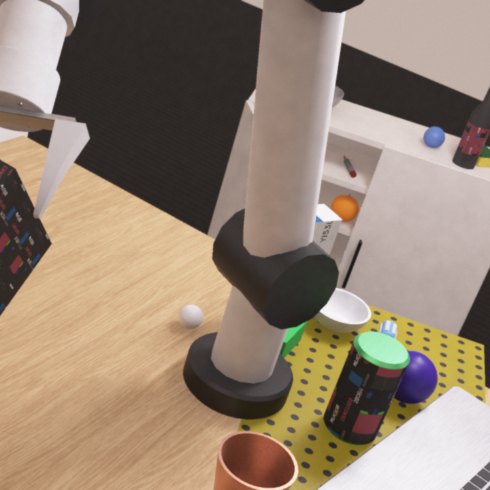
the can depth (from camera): 41 inches
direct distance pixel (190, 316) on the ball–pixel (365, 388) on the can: 10 inches
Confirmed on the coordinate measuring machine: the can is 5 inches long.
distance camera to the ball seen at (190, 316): 45 inches
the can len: 5 inches
